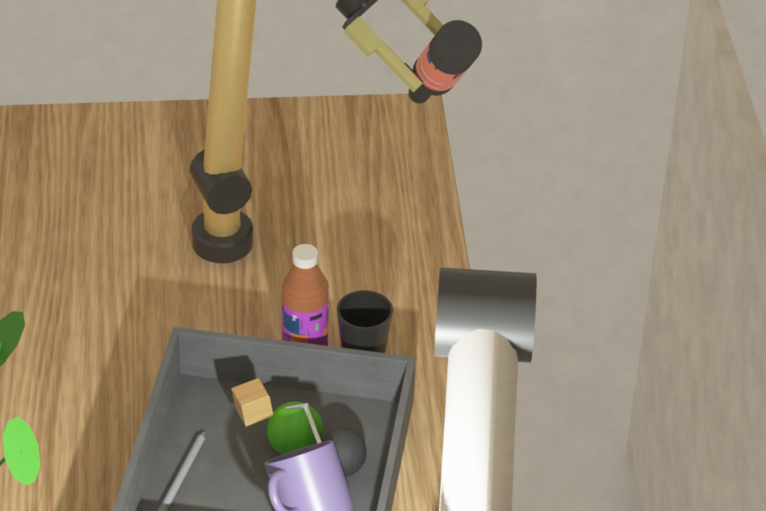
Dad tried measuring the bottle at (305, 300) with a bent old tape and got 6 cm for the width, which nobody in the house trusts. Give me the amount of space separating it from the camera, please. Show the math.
Physical size ≈ 5.6 cm
Endpoints: (282, 294), (328, 294)
Size in the image = 328 - 282 = 46 px
Focal length ≈ 2210 px
Distance from the camera = focal length · physical size / size in the image = 2210 · 5.6 / 46 = 269.0 cm
